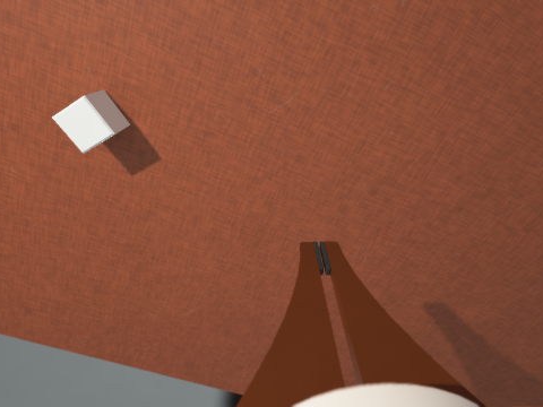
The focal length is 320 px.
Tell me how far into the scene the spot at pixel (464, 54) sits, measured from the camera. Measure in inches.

8.9 inches.

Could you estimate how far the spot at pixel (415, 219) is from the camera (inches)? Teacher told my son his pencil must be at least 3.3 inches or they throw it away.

11.4 inches.

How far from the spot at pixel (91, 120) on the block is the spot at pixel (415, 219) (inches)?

10.7 inches.

